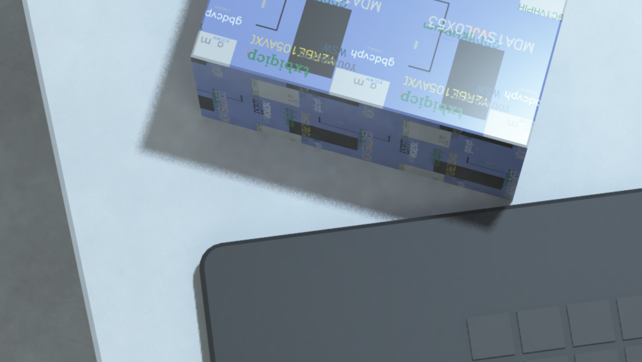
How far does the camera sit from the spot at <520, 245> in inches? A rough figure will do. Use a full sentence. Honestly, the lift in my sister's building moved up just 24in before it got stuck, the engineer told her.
Measured from the camera, the spot at <520, 245> is 35in away.
